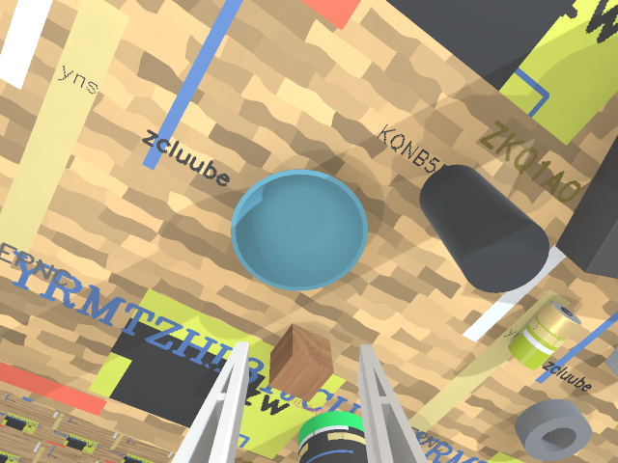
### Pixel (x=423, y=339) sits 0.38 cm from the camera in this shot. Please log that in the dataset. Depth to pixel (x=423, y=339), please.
I think there's been a mix-up: it looks like 34.9 cm, not 0.38 cm.

